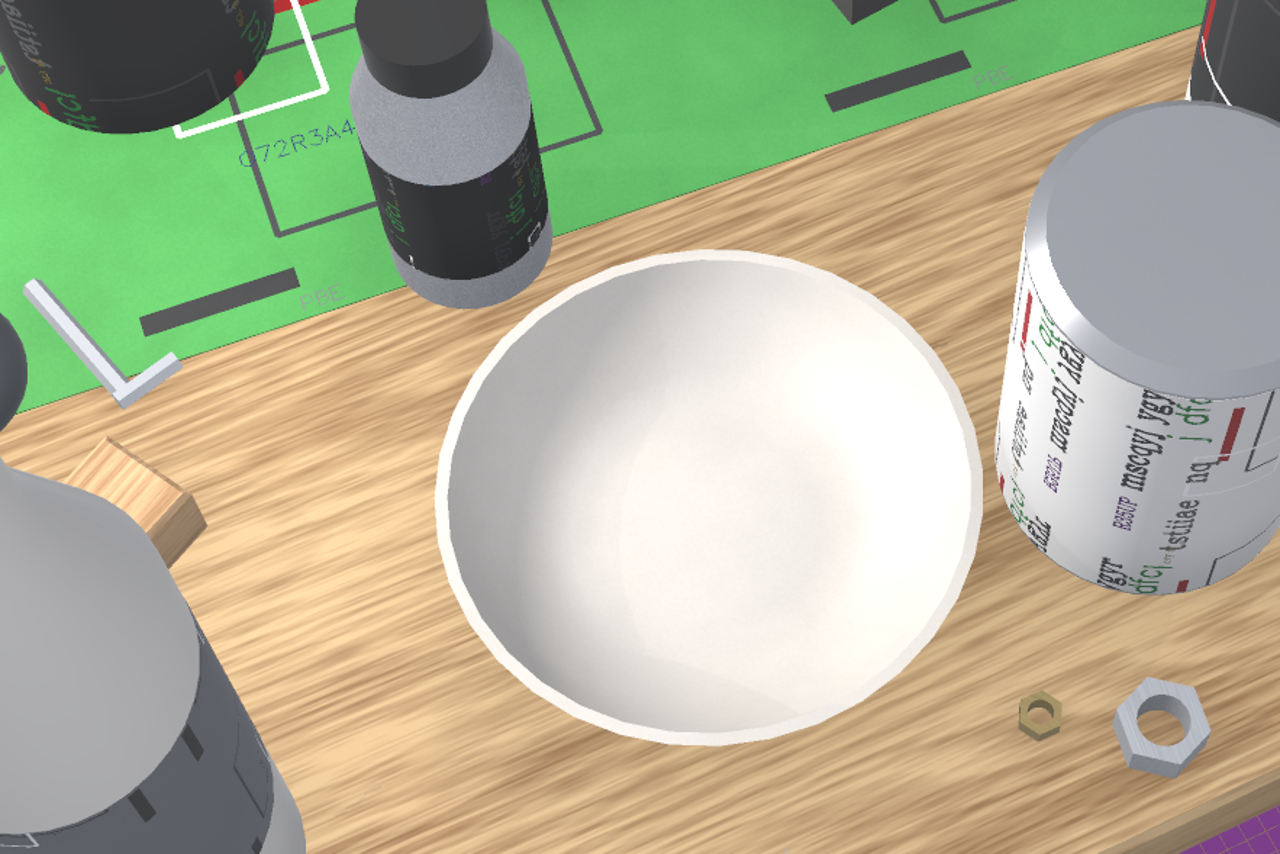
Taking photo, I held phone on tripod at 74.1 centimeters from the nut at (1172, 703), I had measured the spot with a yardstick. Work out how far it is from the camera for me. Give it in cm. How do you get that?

Distance: about 74.1 cm (your figure)
No estimate is needed, so the answer is 74.1 cm.
